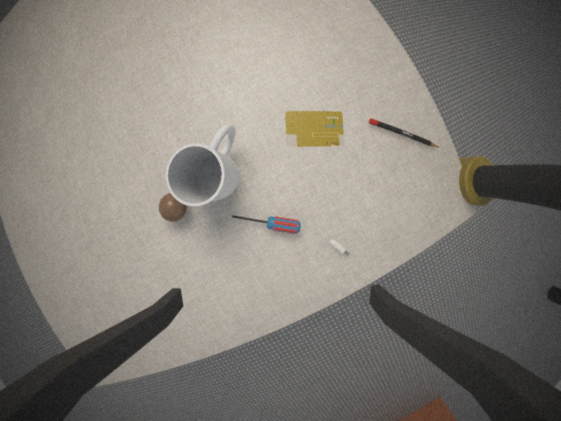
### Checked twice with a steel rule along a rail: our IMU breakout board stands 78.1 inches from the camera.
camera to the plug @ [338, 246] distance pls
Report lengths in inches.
14.7 inches.

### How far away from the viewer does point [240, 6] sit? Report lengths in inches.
13.2 inches.

